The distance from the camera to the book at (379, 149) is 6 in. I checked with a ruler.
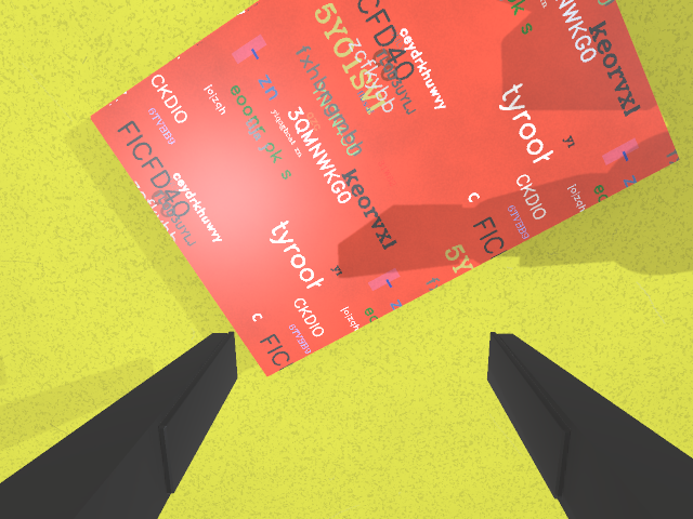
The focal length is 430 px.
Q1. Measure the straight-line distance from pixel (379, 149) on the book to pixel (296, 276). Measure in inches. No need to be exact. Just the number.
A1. 2

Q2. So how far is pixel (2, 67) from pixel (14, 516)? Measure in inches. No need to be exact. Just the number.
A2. 7

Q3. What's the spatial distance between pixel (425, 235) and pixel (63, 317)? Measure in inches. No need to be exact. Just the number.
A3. 6

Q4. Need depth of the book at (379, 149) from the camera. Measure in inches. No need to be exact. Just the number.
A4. 6

